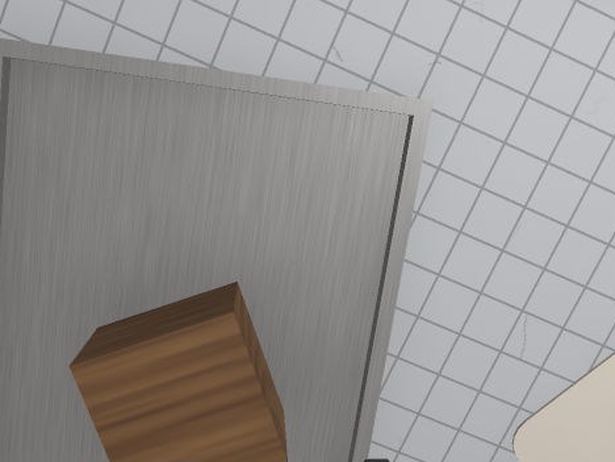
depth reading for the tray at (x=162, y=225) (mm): 235
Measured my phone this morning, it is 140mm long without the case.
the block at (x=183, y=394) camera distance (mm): 210
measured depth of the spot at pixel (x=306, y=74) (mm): 231
